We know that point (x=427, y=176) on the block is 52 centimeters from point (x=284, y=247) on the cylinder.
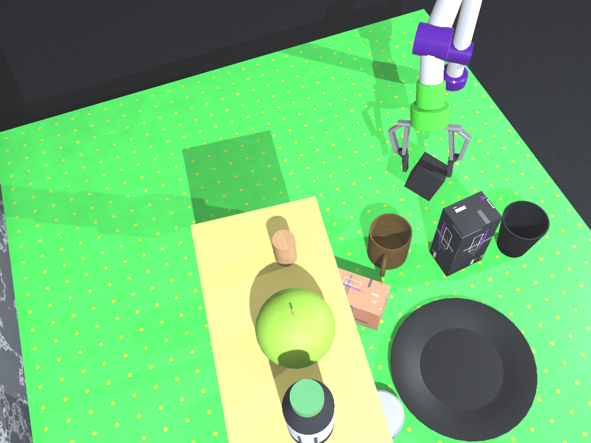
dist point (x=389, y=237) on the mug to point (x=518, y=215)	26.6 centimeters
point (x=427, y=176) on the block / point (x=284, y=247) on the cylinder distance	52 centimeters
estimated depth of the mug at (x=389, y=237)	119.7 centimeters
